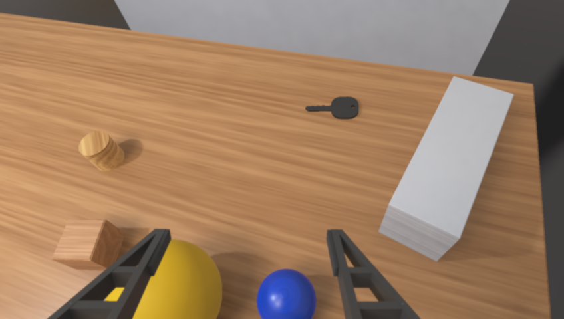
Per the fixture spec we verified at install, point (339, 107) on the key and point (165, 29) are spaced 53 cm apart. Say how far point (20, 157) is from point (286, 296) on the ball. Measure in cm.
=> 27.4 cm
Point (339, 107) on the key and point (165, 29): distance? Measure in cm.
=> 53 cm
